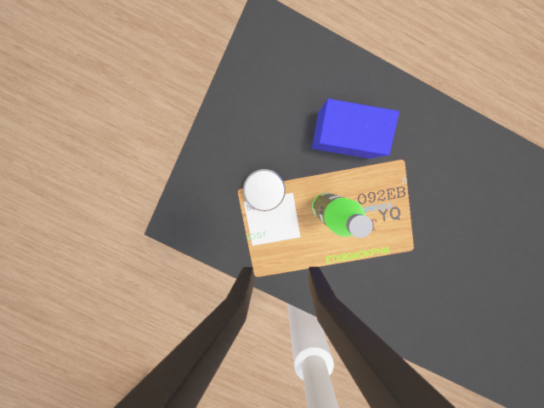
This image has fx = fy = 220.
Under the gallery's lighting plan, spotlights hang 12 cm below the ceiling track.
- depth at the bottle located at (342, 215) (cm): 31.7
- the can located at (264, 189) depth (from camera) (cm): 43.9
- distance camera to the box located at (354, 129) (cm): 38.2
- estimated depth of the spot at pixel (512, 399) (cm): 53.6
